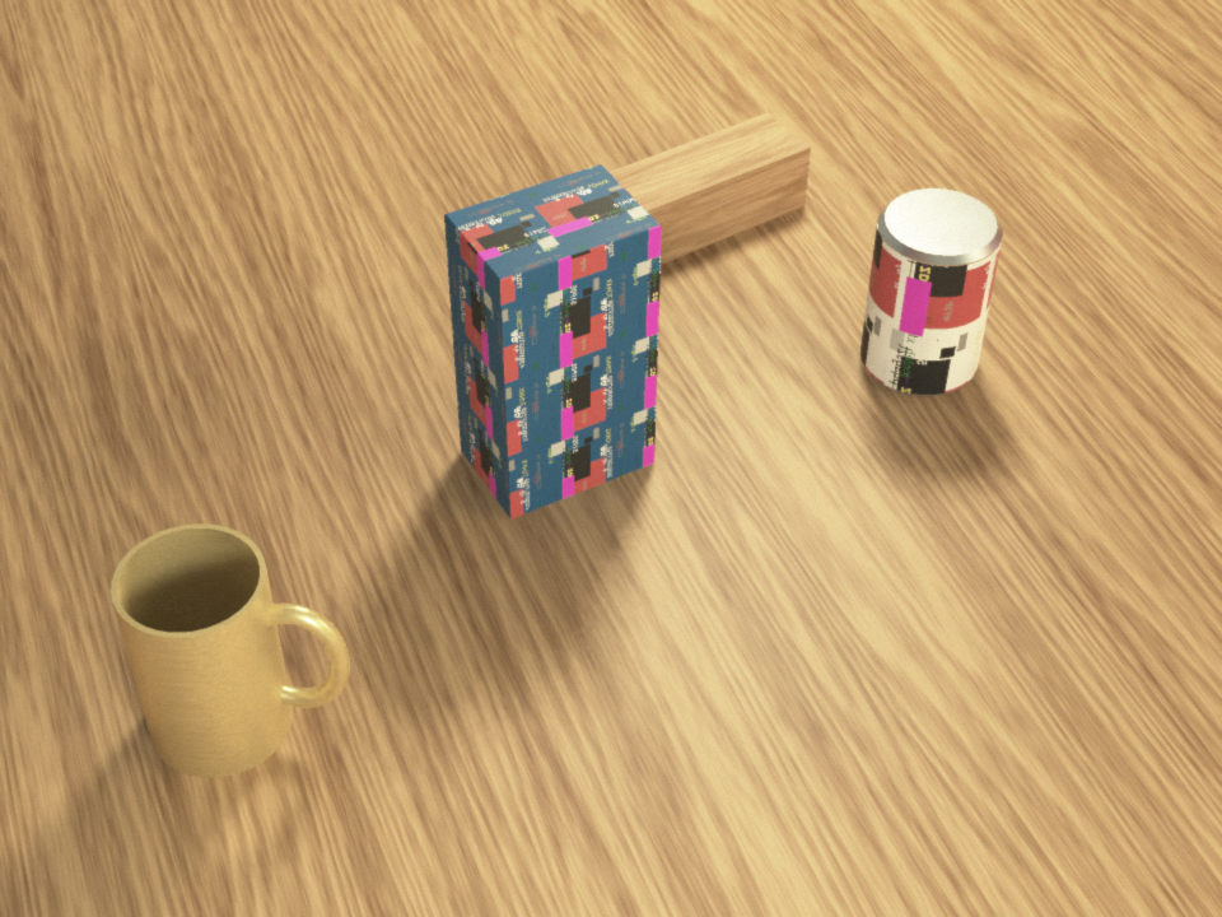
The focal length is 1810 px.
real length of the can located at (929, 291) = 12.6 cm
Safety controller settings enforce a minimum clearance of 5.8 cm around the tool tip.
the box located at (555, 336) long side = 18.7 cm
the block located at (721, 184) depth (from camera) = 120.6 cm
